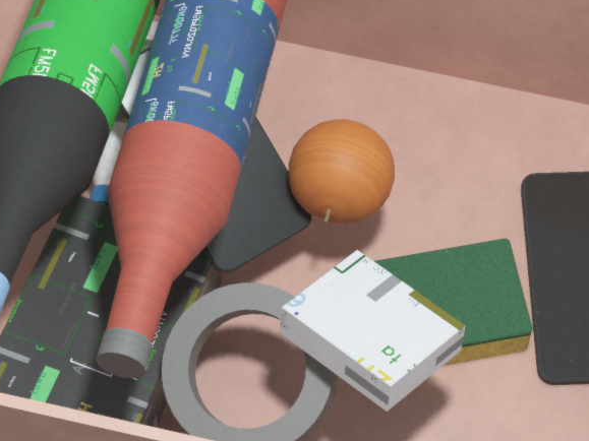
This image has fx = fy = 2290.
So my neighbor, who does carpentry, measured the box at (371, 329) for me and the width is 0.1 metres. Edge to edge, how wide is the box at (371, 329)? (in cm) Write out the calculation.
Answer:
True size = 10.0 cm (as stated)
No estimate is needed, so the answer is 10.0 cm.
